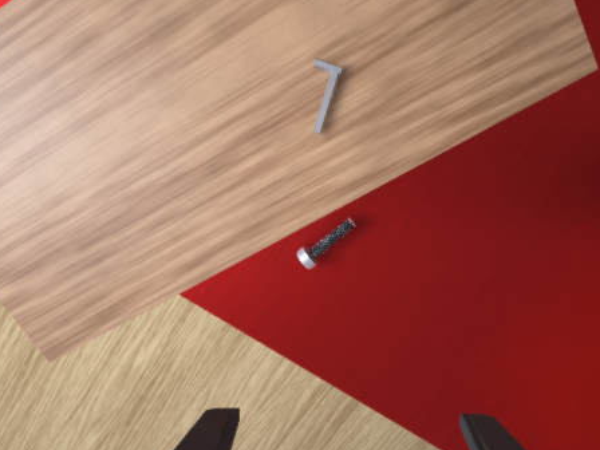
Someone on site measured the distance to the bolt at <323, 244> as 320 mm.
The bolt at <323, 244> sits 320 mm from the camera.
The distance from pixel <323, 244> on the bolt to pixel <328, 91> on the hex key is 120 mm.
